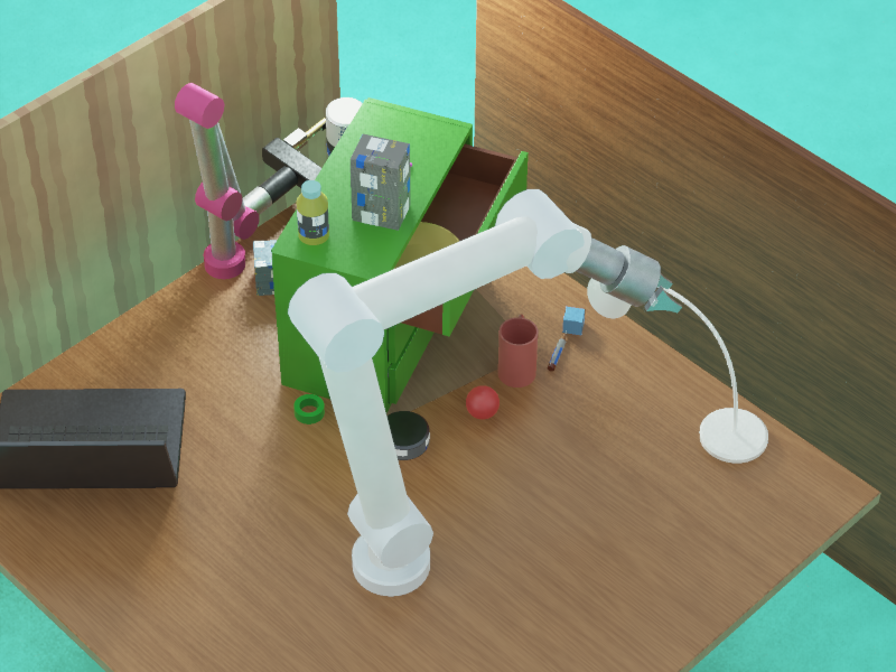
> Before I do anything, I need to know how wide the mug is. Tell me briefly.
Probably around 6 centimeters.
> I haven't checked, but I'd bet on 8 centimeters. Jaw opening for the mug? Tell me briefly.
Just about 6 centimeters.
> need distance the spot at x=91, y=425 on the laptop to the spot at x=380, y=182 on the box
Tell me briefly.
It's about 65 centimeters.
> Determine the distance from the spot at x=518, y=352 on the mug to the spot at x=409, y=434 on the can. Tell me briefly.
They're about 23 centimeters apart.
